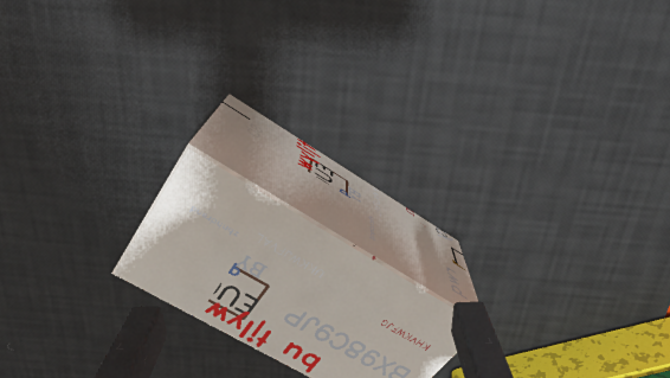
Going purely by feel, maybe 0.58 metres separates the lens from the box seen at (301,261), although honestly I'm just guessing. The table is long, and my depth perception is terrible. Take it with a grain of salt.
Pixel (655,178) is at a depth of 0.19 metres.
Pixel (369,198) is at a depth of 0.18 metres.
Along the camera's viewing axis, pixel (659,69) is 0.17 metres out.
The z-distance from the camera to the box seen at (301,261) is 0.15 metres.
